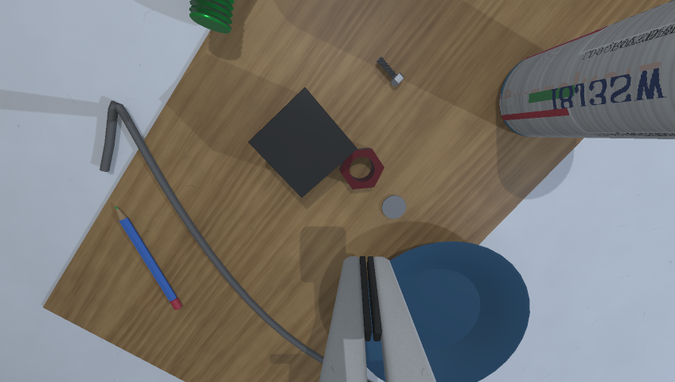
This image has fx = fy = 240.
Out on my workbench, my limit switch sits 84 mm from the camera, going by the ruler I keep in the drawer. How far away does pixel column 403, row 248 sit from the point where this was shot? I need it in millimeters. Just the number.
233
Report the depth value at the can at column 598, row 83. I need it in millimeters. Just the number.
125
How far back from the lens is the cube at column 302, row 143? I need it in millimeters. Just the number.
157
